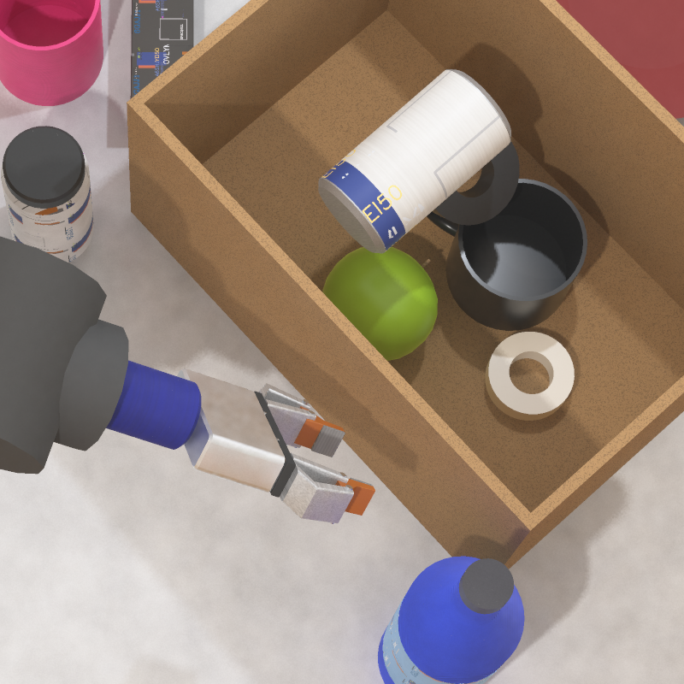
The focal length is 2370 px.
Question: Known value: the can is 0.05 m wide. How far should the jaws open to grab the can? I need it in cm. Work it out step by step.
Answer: Physical size ≈ 5.0 cm (as stated)
So the width is 5.0 cm.
